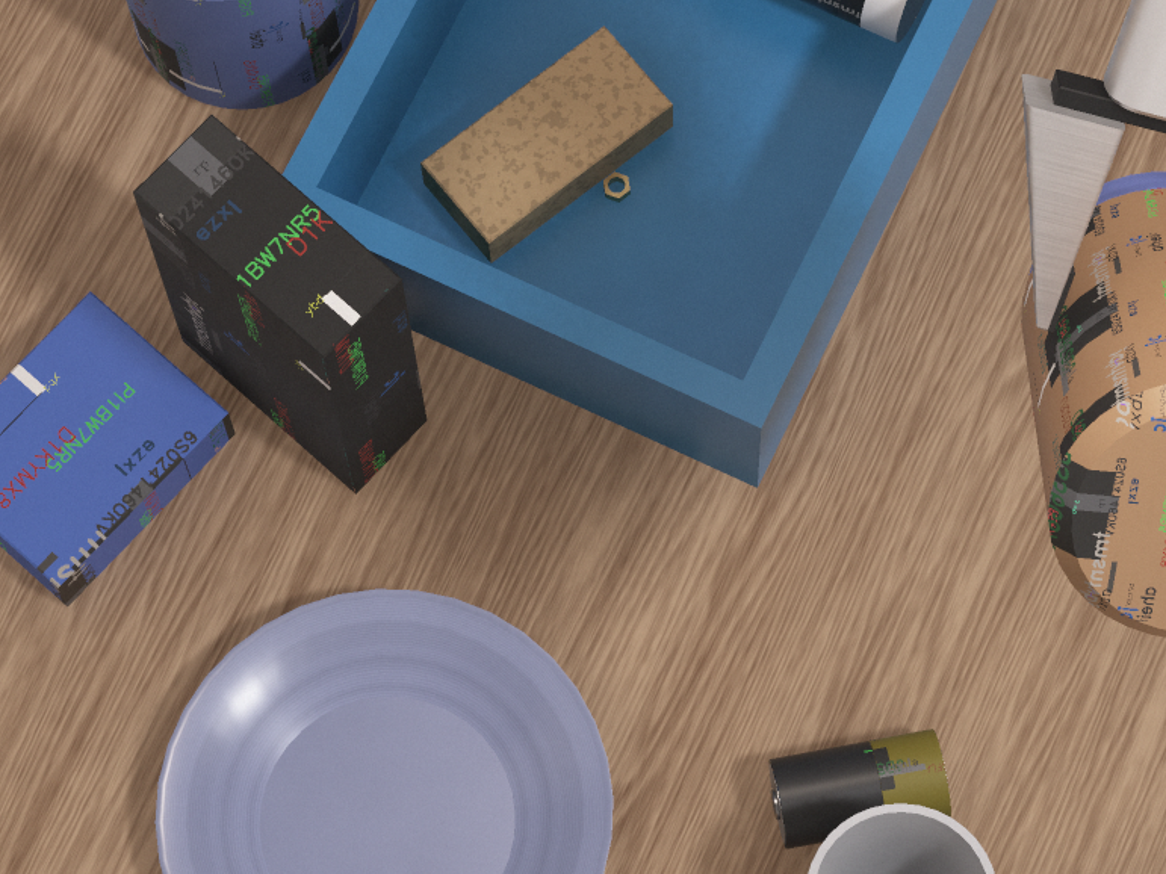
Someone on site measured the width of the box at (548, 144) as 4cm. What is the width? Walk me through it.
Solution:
Actual size ≈ 4.0 cm (as stated)
Answer: 4.0 cm
